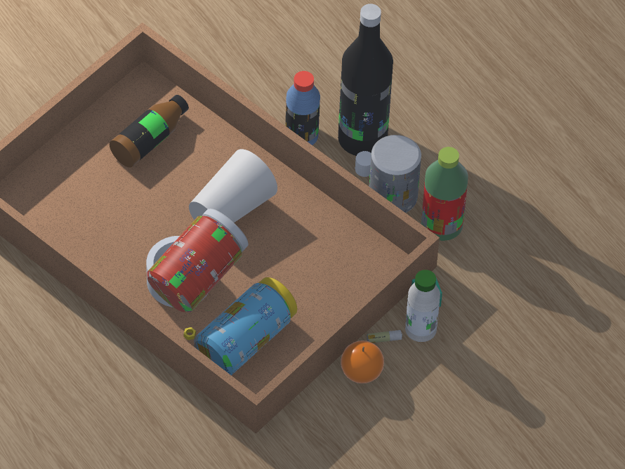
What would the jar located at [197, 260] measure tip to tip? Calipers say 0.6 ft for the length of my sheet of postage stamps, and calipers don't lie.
I'd put the jar located at [197, 260] at 0.5 ft.
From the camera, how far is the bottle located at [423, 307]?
Depth: 16.6 ft.
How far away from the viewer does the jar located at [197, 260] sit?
Roughly 16.6 ft.
